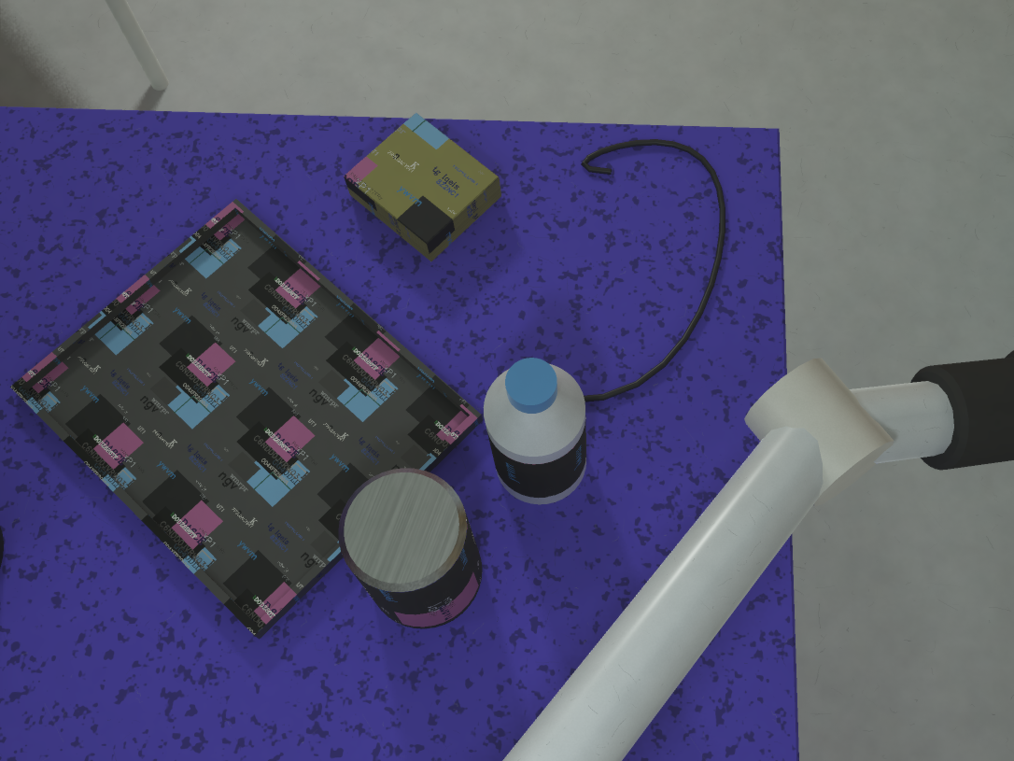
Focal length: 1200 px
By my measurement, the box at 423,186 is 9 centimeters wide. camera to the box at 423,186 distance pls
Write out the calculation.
Actual span = 9.0 cm (your figure)
Edges: (376, 146), (471, 224)
Span in the image = sqrt((471 - 376)^2 + (224 - 146)^2) = 123 px
Depth = focal length * actual span / span in the image = 1200 * 9.0 / 123 = 87.8 cm
